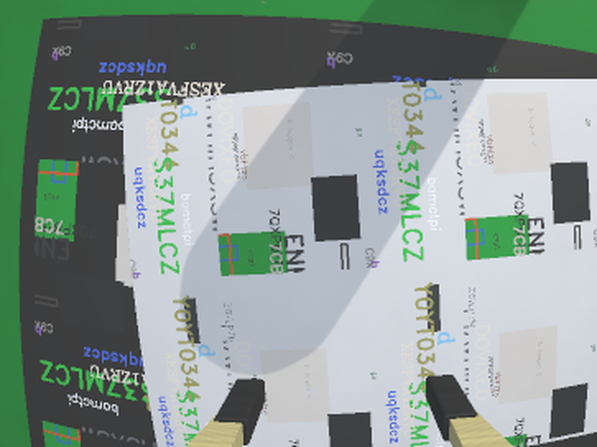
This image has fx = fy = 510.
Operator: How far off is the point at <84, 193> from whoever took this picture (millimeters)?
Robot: Approximately 268 mm
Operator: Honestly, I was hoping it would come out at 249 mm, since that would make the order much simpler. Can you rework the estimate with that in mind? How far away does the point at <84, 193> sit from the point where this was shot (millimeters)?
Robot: Approximately 268 mm
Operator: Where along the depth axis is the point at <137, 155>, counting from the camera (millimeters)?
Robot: Approximately 263 mm
